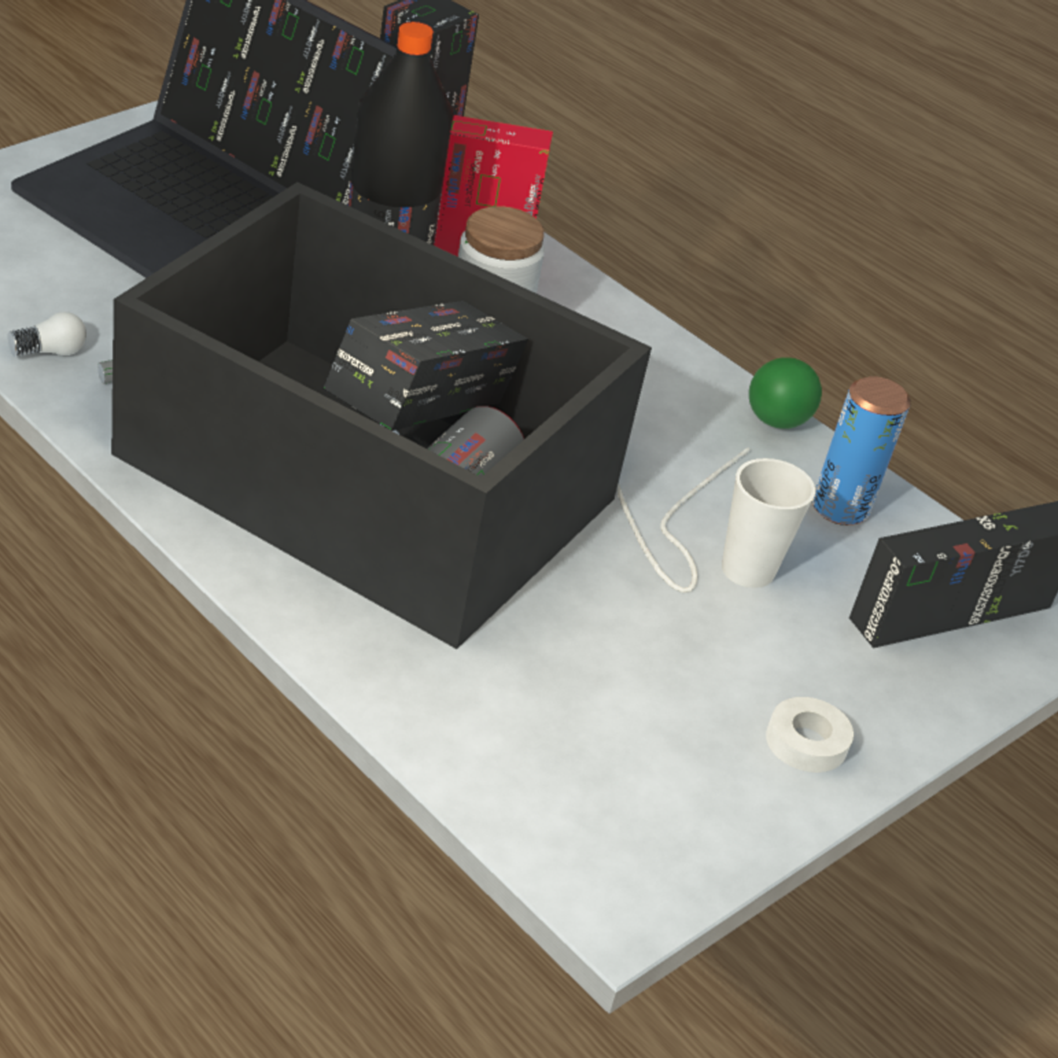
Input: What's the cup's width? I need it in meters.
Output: 0.06 metres
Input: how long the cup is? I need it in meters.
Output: 0.11 metres
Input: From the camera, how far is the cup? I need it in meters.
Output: 1.64 metres
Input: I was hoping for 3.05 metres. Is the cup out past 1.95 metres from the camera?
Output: no
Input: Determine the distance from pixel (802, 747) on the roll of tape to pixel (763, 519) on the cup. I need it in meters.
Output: 0.21 metres
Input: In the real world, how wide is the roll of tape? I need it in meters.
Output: 0.06 metres
